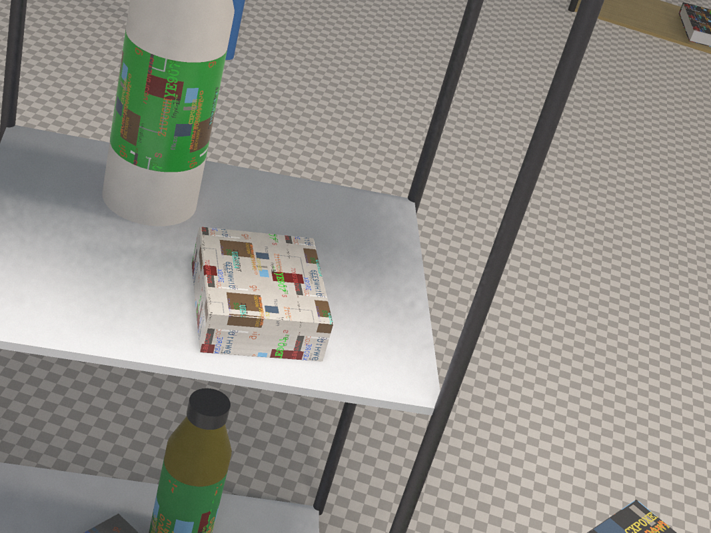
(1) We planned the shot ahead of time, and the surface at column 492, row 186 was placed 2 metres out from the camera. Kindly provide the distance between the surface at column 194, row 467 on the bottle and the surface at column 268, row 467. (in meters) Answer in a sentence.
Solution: It comes to 0.235 metres.
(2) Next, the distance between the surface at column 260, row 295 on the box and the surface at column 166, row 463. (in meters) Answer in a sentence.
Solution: I get 0.342 metres.
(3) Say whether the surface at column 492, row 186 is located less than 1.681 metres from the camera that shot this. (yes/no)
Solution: no
